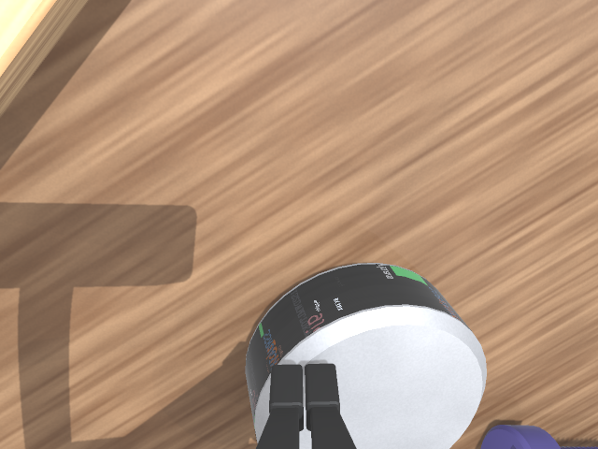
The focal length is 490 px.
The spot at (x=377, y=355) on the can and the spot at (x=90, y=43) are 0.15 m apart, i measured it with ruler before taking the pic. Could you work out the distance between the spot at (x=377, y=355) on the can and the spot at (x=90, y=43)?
0.15 m

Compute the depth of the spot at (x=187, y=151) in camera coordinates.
~0.181 m

